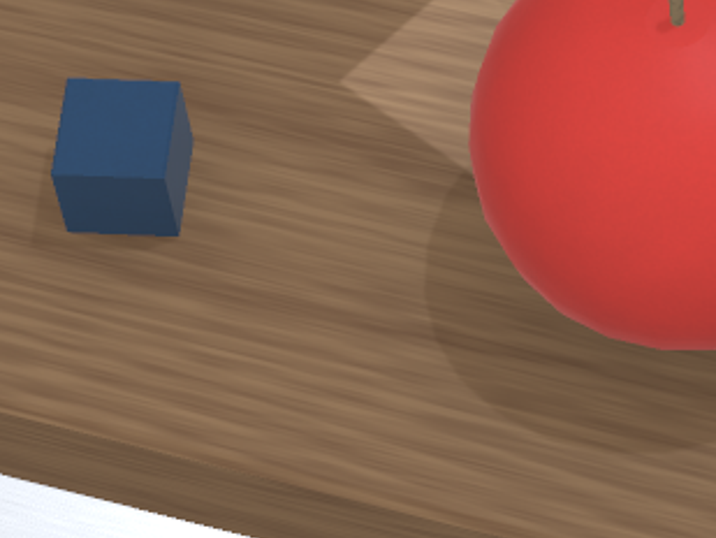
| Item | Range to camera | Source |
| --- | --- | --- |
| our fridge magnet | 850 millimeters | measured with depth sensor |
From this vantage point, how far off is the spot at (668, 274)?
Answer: Relative to the camera, the spot at (668, 274) sits at a depth of 904 millimeters.
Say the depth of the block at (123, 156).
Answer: Measured from the camera, the block at (123, 156) is 961 millimeters away.
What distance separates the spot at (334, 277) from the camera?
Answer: The depth of the spot at (334, 277) is 968 millimeters.
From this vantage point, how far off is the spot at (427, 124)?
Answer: The camera depth at the spot at (427, 124) is 984 millimeters.
